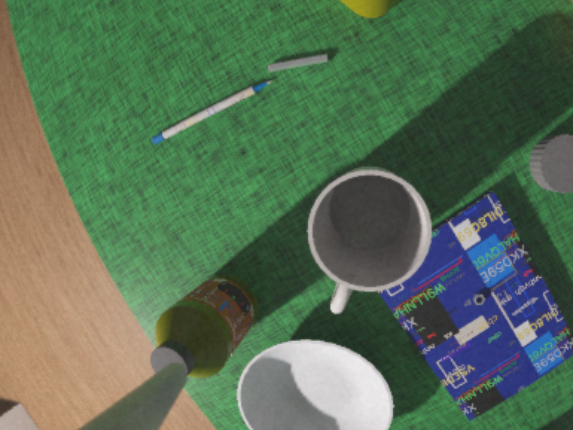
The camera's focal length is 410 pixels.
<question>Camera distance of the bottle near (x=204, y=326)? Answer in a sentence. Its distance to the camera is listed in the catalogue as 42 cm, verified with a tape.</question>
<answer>No need to estimate: it's 42 cm.</answer>
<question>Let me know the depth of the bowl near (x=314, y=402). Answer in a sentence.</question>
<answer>It's 55 cm away.</answer>
